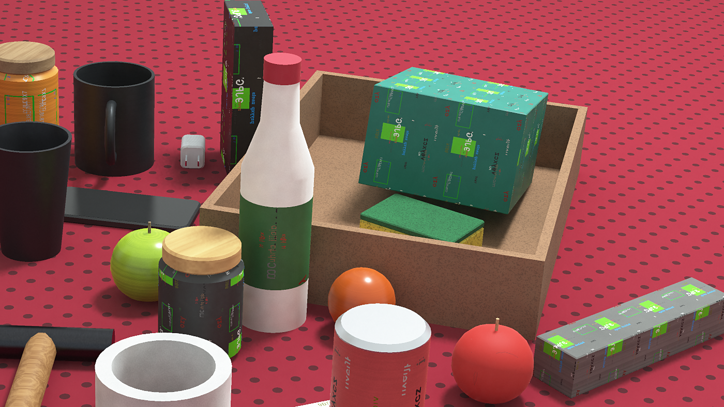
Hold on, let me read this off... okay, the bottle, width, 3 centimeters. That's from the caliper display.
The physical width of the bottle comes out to 3 centimeters.
